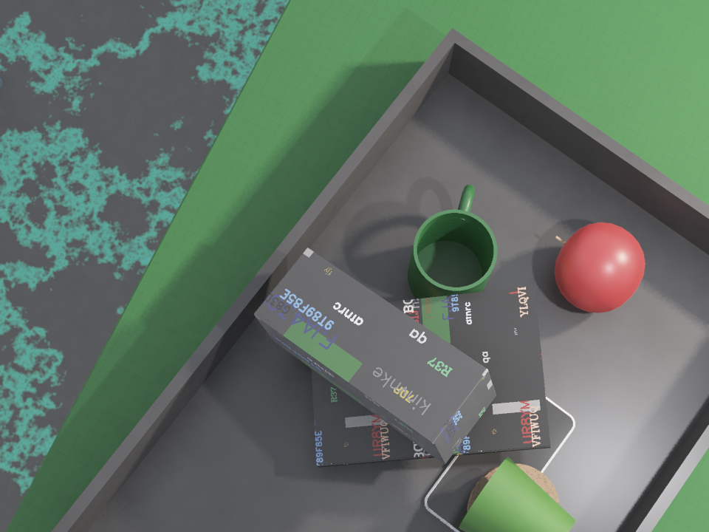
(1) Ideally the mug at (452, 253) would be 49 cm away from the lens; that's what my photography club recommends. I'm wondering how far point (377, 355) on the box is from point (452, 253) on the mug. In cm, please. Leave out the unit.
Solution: 20
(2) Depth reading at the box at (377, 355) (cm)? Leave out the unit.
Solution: 103.2
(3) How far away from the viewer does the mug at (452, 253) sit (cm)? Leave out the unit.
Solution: 119.8
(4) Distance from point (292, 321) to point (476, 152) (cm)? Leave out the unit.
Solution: 28.4
